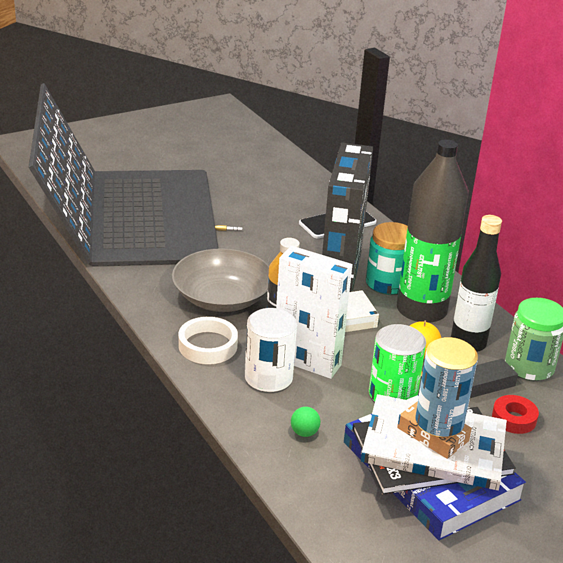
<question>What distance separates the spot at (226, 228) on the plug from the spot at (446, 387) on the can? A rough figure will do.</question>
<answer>0.7 m</answer>
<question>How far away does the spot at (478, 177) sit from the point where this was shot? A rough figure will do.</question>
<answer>3.1 m</answer>
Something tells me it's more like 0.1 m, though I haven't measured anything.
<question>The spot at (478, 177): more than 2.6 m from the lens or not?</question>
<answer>Yes</answer>
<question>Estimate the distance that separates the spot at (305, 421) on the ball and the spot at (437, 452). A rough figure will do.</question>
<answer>0.2 m</answer>
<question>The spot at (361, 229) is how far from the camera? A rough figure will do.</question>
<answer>1.8 m</answer>
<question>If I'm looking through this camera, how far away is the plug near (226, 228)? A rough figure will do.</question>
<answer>1.9 m</answer>
